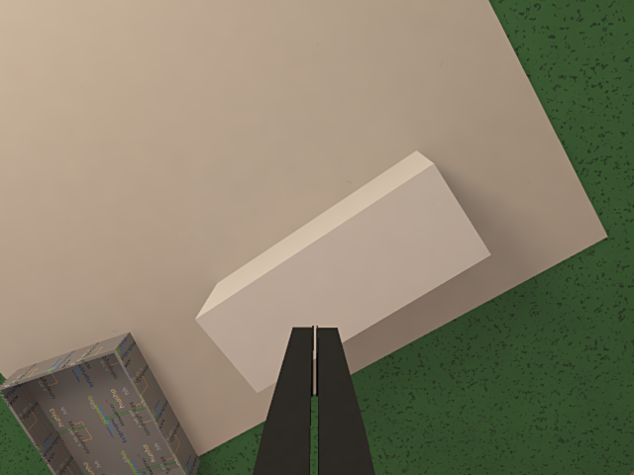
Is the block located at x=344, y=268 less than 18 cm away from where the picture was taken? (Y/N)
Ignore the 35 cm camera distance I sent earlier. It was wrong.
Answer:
N
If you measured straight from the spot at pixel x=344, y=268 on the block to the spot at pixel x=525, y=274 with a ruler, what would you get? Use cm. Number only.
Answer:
13.7
